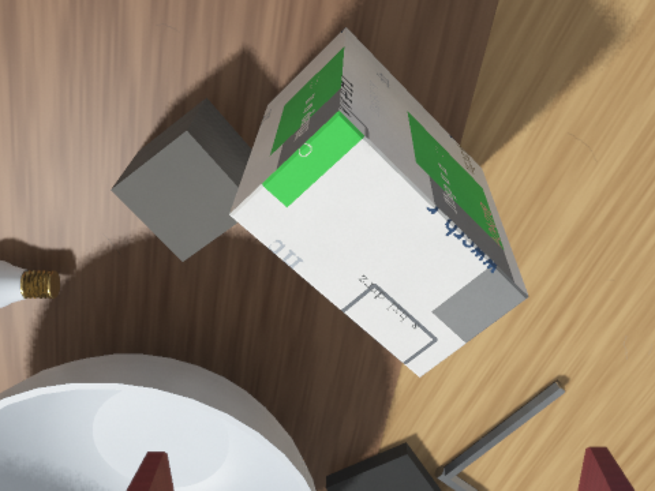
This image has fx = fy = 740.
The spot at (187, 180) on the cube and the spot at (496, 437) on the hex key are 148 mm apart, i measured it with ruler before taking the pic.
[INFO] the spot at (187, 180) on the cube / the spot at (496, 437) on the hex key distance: 148 mm
